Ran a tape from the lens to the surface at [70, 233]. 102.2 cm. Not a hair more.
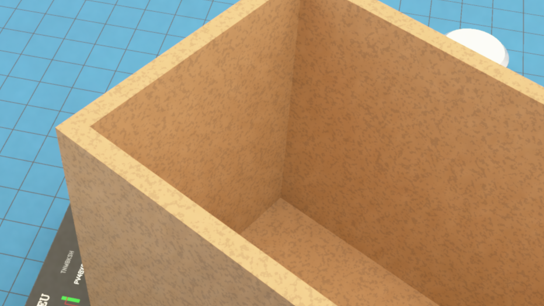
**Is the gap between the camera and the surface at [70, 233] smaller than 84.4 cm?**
no

